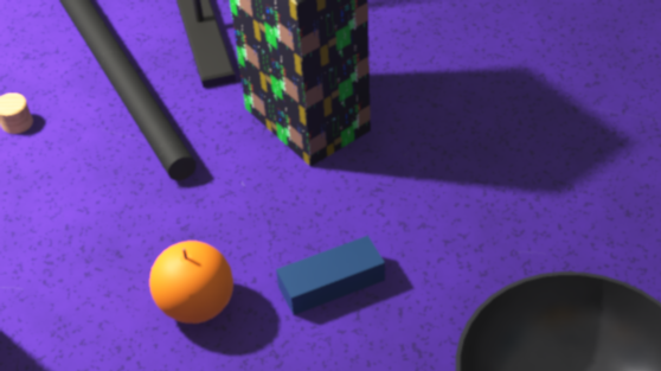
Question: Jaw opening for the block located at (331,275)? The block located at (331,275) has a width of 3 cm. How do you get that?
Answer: Physical size = 3.0 cm (your figure)
Answer: 3.0 cm
